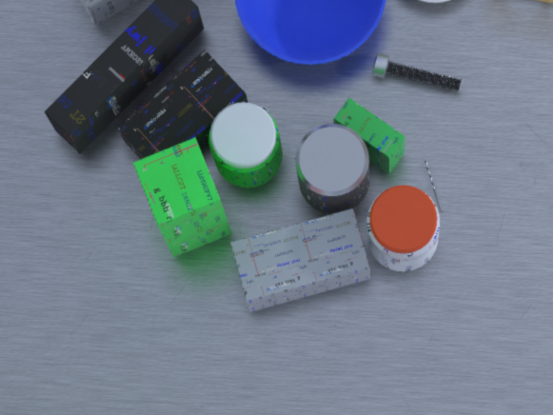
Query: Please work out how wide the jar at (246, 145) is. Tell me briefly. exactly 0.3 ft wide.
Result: 0.3 ft wide.
